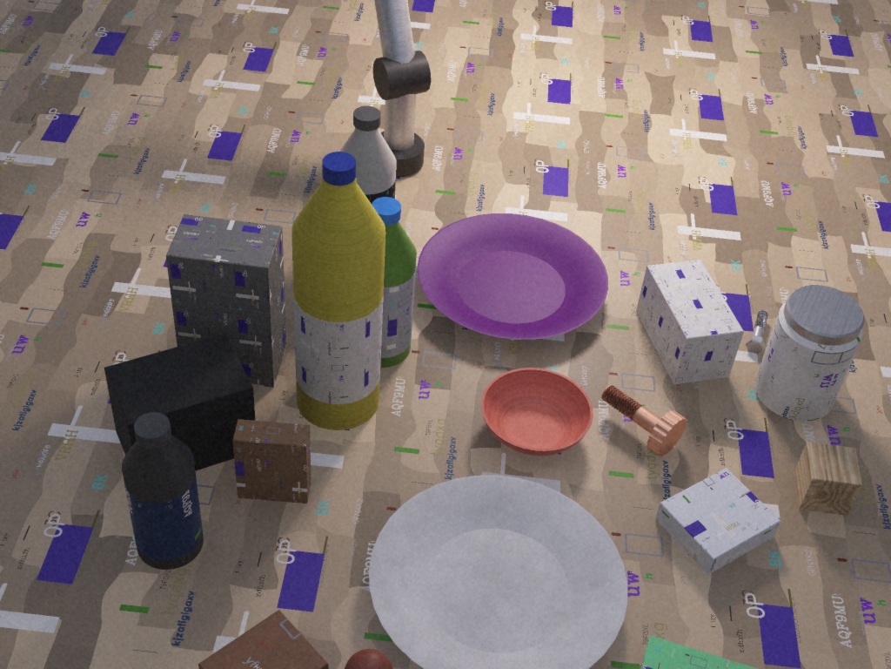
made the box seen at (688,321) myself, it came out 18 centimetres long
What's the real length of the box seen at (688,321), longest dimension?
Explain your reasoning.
Physical size ≈ 18.0 cm (as stated)
There's nothing to calculate: the length is 18.0 cm.
